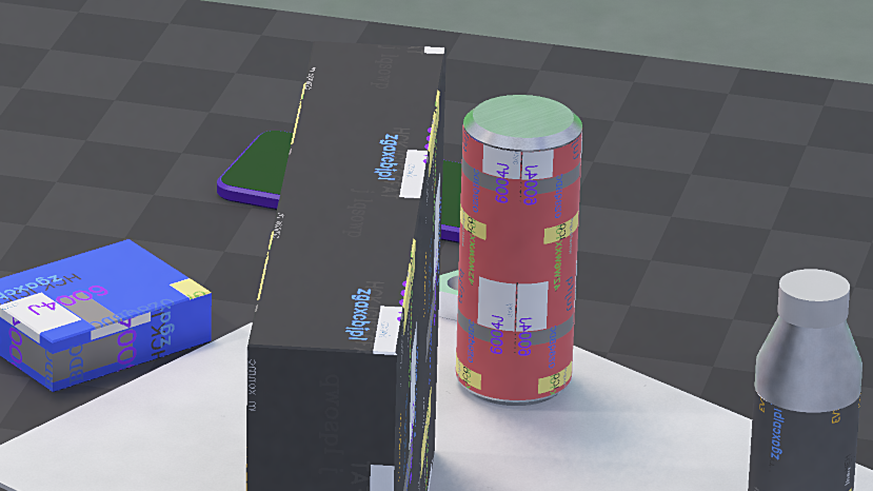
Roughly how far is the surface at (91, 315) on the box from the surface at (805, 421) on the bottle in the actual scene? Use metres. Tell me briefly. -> About 0.36 meters, straight-line.
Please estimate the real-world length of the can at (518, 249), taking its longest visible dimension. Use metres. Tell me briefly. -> Probably 0.14 meters.
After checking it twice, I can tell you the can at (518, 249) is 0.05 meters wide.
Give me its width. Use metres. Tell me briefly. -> 0.05 meters
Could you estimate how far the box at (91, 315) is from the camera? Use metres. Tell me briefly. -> The depth is 2.26 meters.
